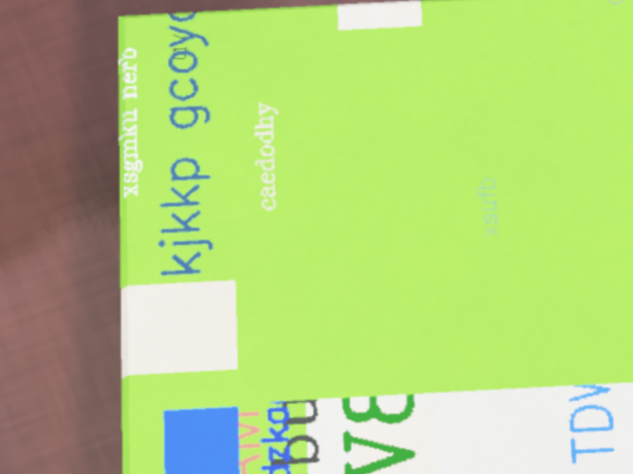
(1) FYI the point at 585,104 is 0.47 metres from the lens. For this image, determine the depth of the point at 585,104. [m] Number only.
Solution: 0.47
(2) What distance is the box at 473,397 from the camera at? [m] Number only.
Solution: 0.46
